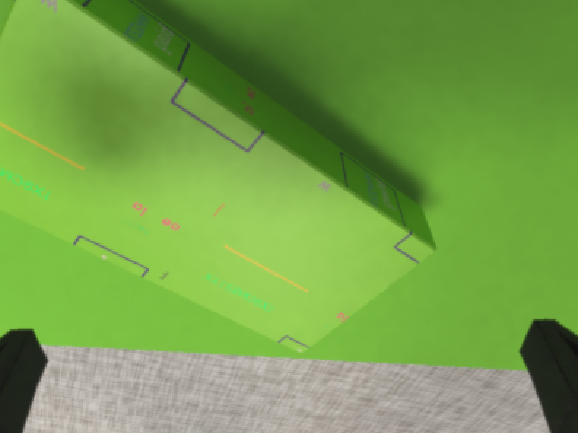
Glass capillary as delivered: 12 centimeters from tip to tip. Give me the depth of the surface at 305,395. Its depth is about 28 centimeters.
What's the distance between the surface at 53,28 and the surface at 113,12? 1.6 centimeters or so.
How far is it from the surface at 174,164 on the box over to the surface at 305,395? About 17.9 centimeters apart.
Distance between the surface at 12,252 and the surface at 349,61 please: roughly 15.8 centimeters
